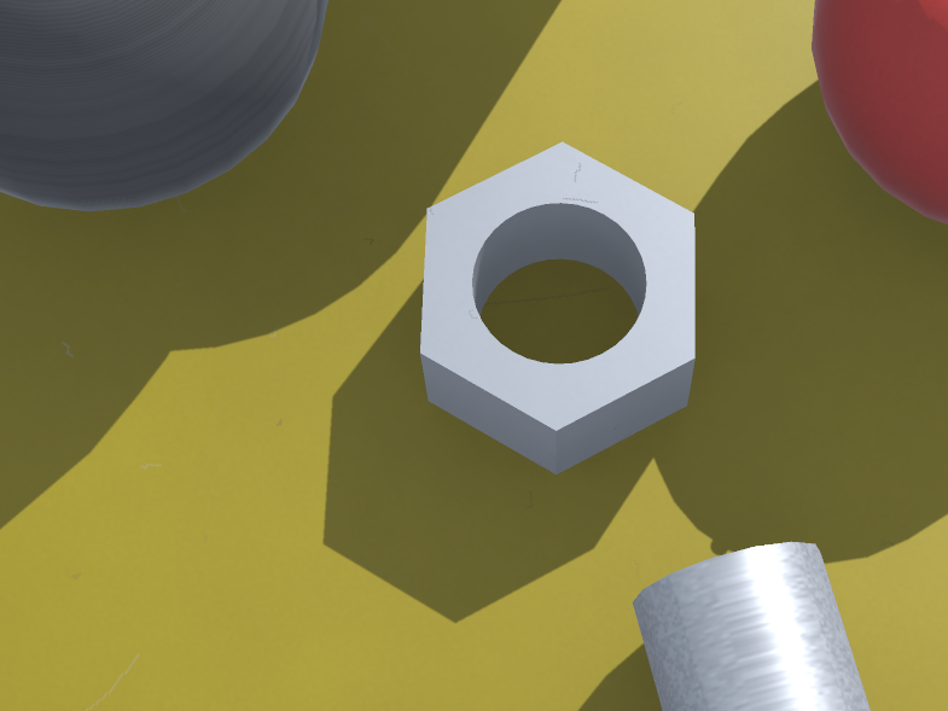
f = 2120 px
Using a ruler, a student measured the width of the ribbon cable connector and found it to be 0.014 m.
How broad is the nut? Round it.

0.04 m.

